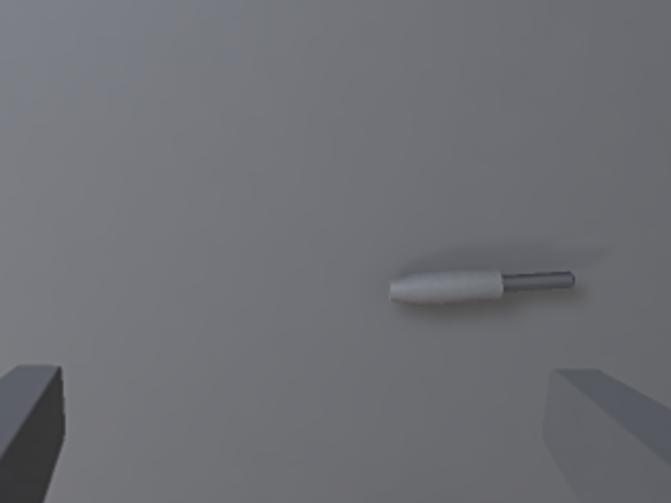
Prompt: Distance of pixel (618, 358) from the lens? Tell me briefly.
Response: Measured from the camera, pixel (618, 358) is 21.6 cm away.

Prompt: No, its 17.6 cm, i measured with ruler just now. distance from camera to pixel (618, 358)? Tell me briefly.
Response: The camera is separated from pixel (618, 358) by 17.6 cm.

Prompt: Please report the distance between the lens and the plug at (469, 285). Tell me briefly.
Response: The range from the camera to the plug at (469, 285) is 16 cm.

